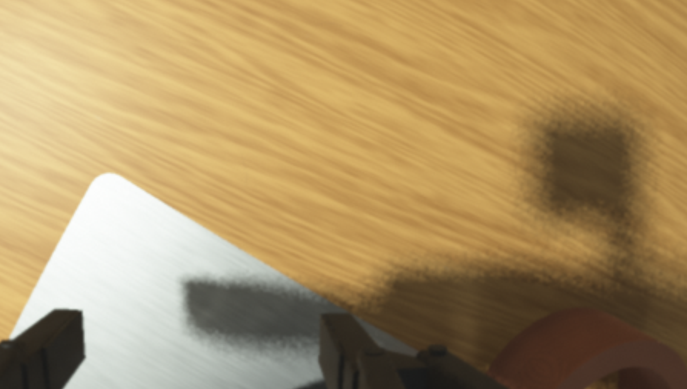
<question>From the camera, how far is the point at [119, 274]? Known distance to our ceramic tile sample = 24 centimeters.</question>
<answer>roughly 22.5 centimeters</answer>
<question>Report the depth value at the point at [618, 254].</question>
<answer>roughly 27 centimeters</answer>
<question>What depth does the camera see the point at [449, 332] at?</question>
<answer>roughly 25.7 centimeters</answer>
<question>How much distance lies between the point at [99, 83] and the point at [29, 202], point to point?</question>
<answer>roughly 5.7 centimeters</answer>
